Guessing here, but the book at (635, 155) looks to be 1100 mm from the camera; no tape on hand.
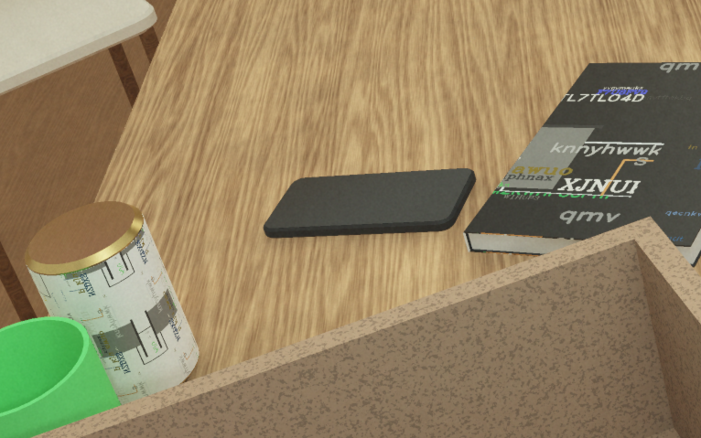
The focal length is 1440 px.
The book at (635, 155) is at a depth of 935 mm.
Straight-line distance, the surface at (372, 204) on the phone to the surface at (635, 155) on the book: 183 mm.
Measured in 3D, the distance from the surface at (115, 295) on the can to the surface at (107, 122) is 2459 mm.
